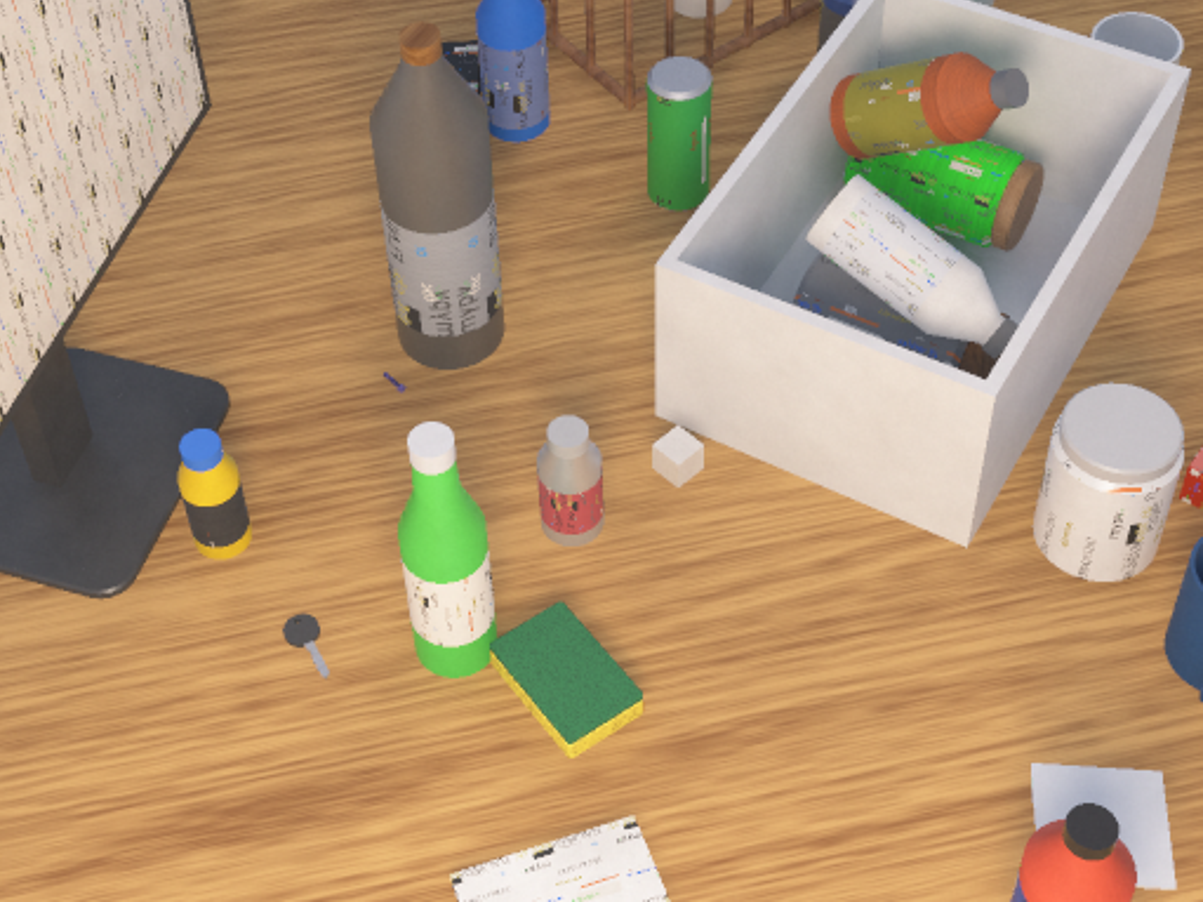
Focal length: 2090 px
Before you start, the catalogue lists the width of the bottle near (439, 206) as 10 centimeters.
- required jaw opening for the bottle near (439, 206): 10 centimeters.
